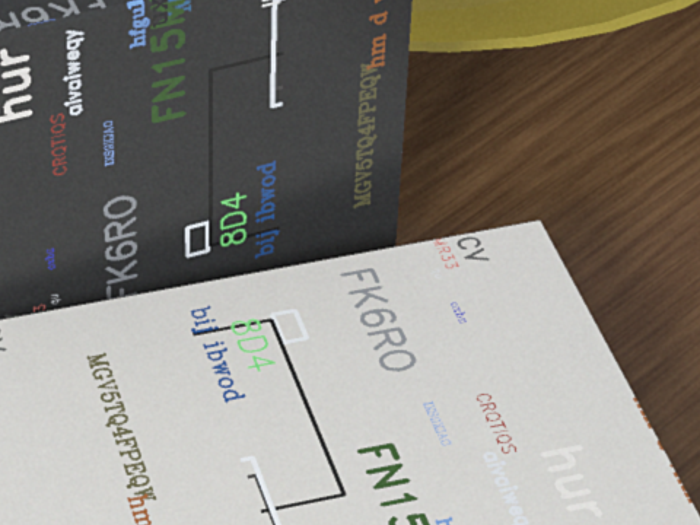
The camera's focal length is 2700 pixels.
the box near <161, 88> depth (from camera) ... 45 cm
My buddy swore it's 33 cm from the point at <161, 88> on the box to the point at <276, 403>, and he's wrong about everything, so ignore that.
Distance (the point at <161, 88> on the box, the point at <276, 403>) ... 6 cm
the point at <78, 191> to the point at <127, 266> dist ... 2 cm
